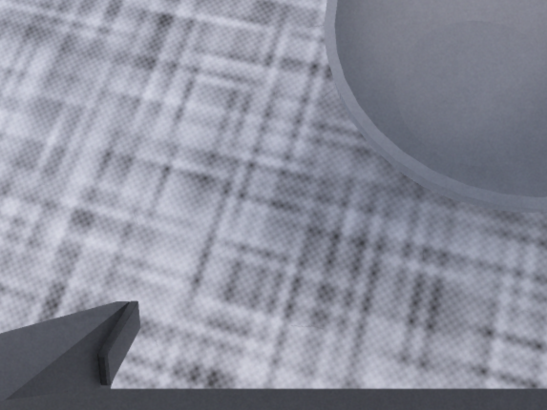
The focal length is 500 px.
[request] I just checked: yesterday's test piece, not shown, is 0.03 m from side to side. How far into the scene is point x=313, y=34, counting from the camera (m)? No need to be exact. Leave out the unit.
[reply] 0.19
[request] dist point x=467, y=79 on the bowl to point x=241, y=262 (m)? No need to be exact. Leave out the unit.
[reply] 0.1
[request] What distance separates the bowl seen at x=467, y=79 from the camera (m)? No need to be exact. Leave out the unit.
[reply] 0.17
